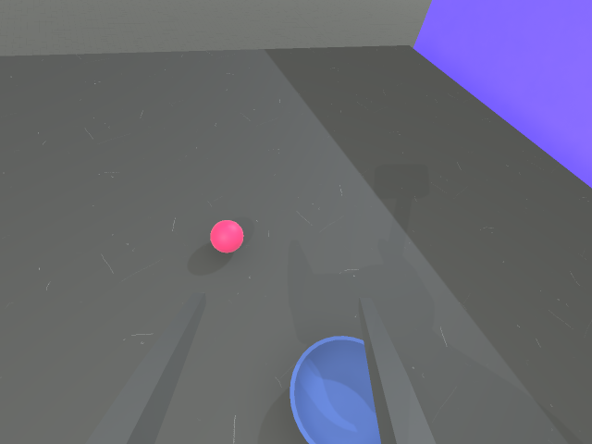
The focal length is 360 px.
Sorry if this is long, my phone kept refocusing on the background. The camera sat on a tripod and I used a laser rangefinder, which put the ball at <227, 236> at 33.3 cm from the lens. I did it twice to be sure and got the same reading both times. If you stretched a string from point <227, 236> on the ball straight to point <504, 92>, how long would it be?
Roughly 60.5 cm.
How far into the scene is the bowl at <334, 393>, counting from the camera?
Roughly 28 cm.
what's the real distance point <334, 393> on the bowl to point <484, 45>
Roughly 69 cm.
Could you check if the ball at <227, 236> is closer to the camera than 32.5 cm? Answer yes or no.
No.
